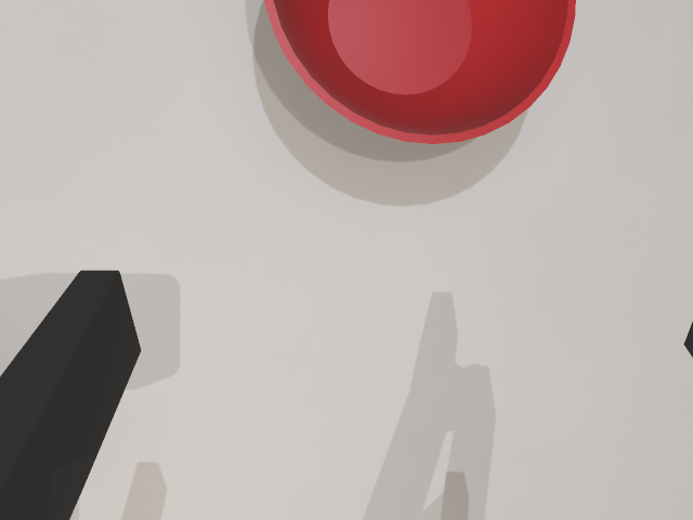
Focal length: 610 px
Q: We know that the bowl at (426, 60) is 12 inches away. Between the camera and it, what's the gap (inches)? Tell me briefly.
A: 12 inches, going by the figure you gave.
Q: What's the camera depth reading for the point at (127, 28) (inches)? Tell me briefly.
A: 11.3 inches.
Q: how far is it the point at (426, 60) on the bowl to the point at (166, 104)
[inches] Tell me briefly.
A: It comes to 5 inches.
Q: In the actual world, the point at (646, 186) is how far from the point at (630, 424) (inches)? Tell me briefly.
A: Straight line: 5 inches.
